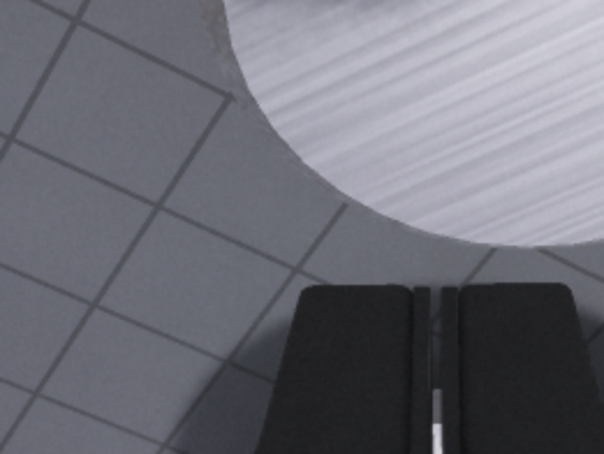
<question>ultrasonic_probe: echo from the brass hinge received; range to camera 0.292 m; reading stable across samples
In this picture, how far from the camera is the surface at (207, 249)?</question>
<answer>0.253 m</answer>
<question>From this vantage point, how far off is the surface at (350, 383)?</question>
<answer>0.119 m</answer>
